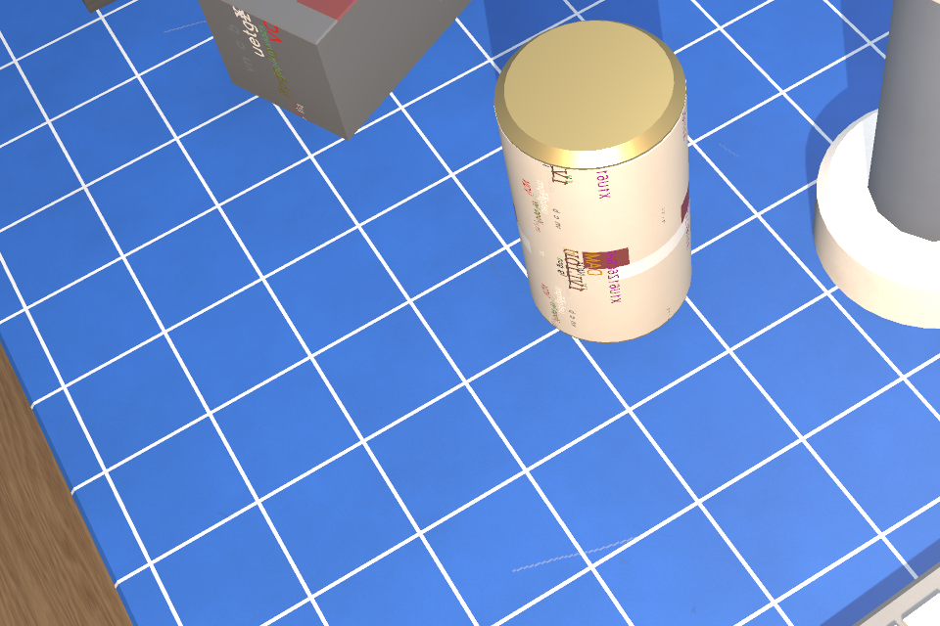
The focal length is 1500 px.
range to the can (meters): 0.501
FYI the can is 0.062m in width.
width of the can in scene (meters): 0.062
